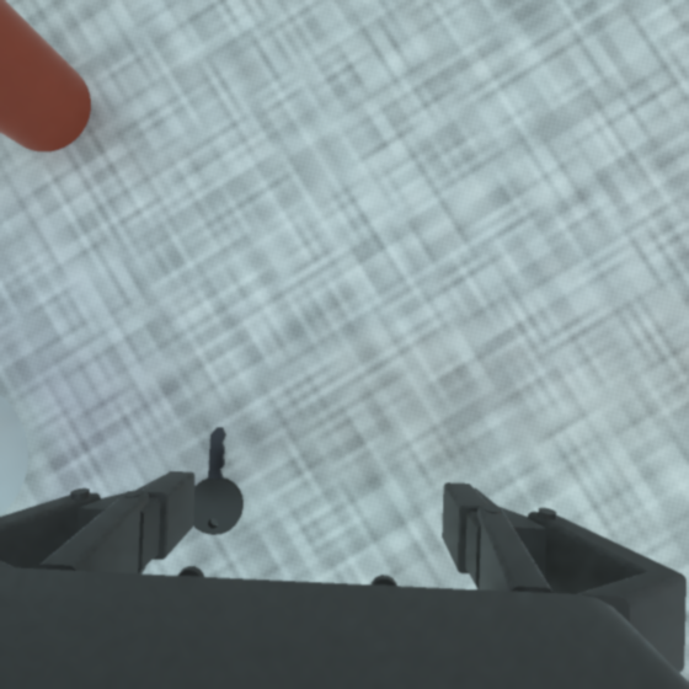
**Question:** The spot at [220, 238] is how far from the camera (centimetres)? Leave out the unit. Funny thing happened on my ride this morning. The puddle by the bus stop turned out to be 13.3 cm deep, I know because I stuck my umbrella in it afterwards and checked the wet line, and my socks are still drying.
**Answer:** 15.7

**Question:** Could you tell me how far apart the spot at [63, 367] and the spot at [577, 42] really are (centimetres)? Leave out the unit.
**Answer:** 24.7

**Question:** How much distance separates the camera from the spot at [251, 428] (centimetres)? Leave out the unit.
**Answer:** 15.4

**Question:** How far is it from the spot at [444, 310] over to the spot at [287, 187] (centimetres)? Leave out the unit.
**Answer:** 8.1

